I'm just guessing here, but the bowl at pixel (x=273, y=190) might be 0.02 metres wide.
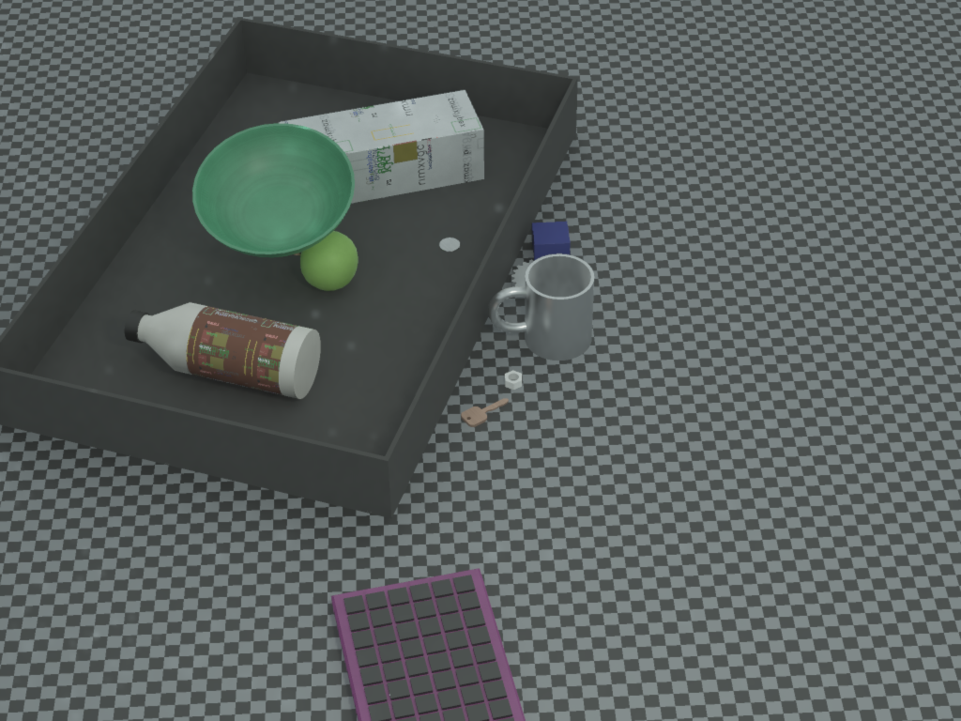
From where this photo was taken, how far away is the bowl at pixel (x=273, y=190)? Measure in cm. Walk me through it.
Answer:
True span ≈ 15.9 cm
Opposite edges: (192, 190), (353, 190)
Span in the image = 353 - 192 = 161 px
Focal length ≈ 1870 px
Distance = focal length * true span / span in the image = 1870 * 15.9 / 161 = 184.7 cm
